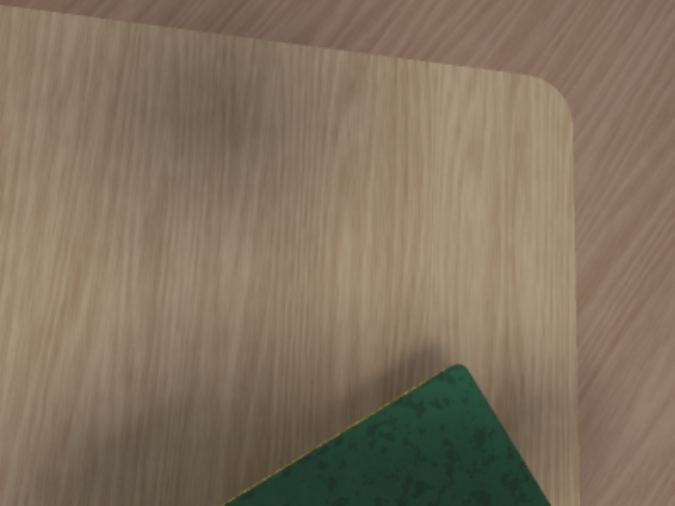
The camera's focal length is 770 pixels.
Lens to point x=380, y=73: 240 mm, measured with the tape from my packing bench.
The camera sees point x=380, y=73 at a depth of 240 mm.
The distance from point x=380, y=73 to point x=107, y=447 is 134 mm.
